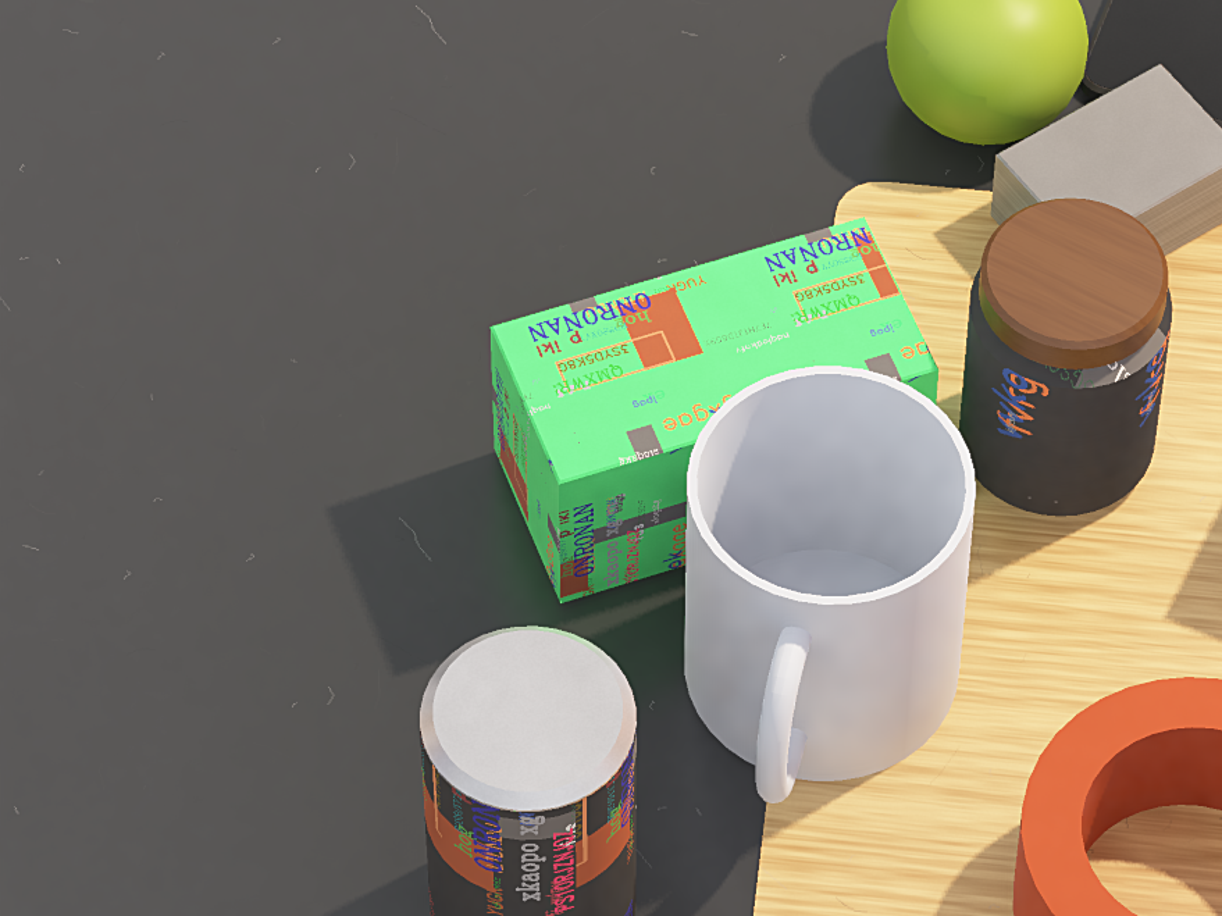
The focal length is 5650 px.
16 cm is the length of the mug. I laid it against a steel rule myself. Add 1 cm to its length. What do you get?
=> 17 cm.
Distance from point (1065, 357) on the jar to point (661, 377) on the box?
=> 15 cm.
